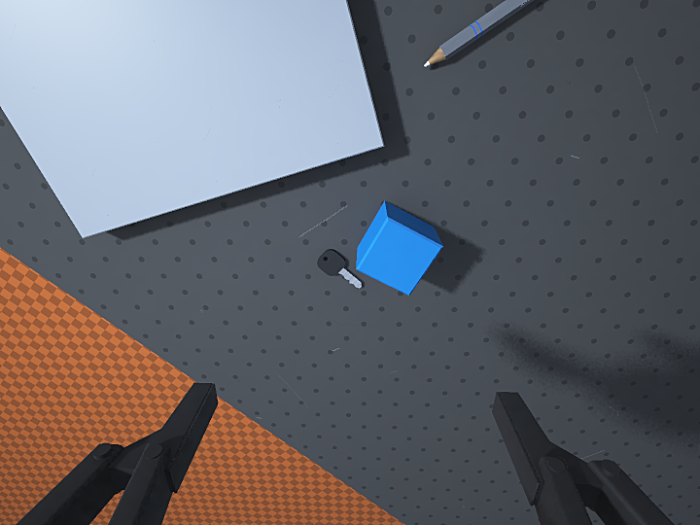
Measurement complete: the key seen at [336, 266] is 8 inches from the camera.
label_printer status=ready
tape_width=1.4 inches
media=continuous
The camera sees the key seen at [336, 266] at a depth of 8 inches.
